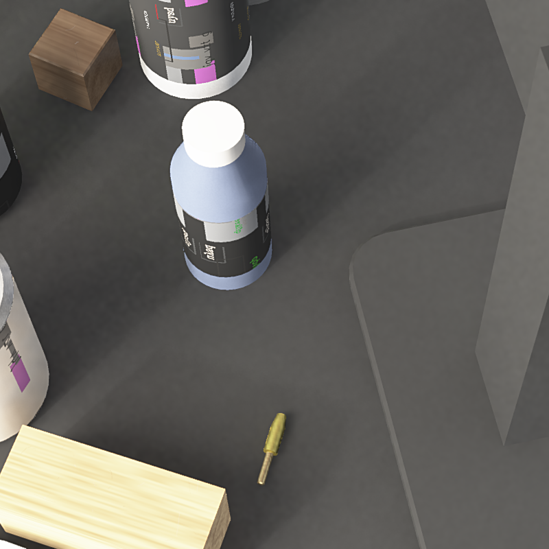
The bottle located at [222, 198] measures 5 cm across.
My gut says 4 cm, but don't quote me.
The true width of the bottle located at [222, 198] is 5 cm.
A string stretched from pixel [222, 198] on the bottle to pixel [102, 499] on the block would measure 16 cm.
